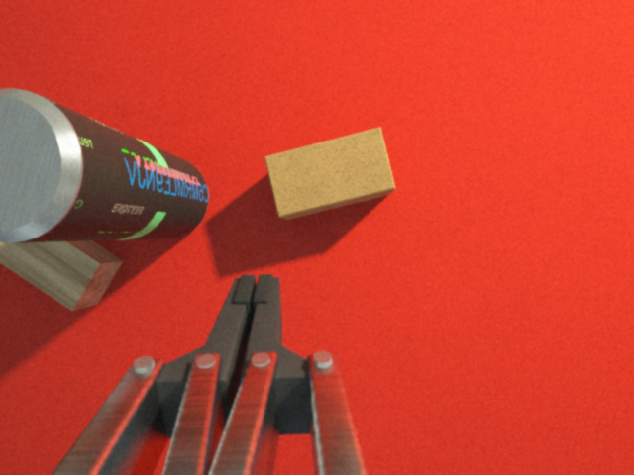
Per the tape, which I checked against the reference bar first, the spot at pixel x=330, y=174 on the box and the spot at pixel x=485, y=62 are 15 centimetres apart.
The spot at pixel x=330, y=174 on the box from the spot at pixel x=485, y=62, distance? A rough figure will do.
15 centimetres, as you mentioned.
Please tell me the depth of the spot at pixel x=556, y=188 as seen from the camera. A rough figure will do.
The depth is 30 centimetres.
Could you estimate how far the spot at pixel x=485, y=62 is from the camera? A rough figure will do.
Depth: 30 centimetres.
